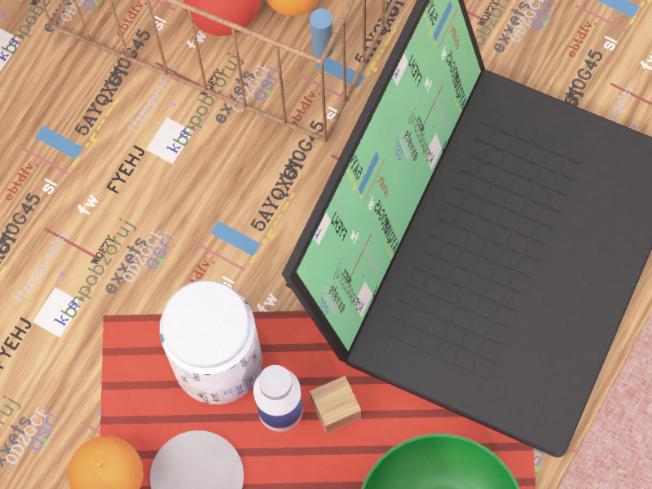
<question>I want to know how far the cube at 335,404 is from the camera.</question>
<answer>1.58 meters</answer>
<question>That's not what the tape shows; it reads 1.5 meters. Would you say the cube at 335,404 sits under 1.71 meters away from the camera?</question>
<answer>Yes</answer>
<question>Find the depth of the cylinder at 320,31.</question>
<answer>1.6 meters</answer>
